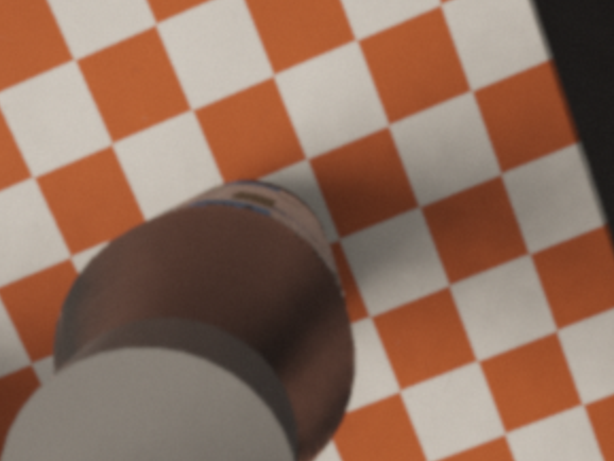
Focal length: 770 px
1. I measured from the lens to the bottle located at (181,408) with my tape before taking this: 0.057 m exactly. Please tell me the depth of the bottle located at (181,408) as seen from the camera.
0.057 m.
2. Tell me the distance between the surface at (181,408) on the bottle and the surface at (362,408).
0.125 m.
